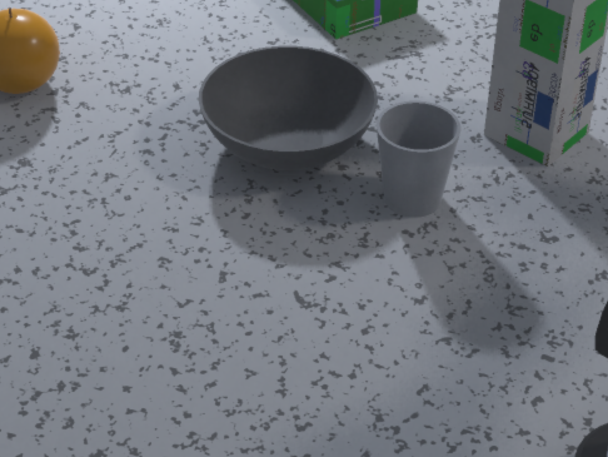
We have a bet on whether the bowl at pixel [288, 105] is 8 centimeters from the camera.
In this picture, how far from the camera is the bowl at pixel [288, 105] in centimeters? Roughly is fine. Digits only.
135

